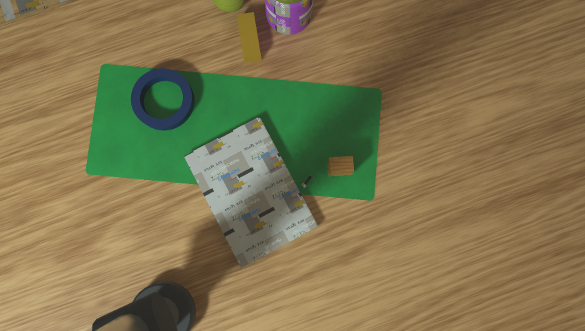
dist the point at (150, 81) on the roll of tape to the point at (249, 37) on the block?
approx. 7.6 inches
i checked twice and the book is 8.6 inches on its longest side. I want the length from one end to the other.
8.6 inches
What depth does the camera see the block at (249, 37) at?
approx. 34.5 inches
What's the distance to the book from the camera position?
approx. 33.6 inches
